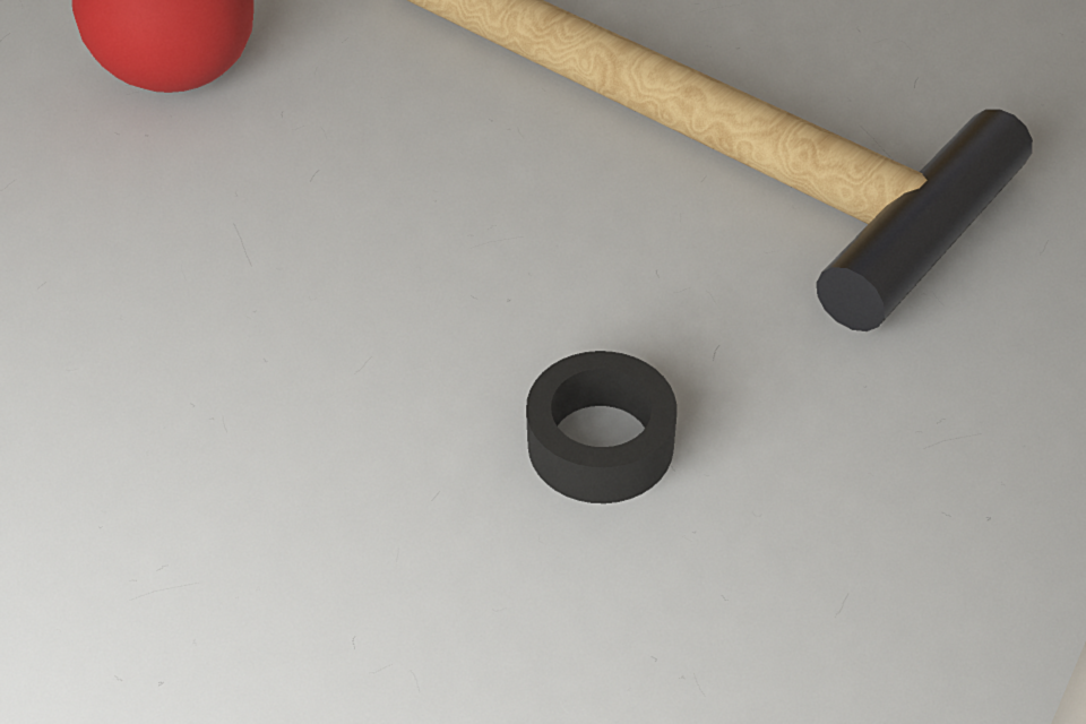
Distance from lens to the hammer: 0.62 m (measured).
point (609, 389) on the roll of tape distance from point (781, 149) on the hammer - 0.16 m.
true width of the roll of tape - 0.06 m.
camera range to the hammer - 0.62 m.
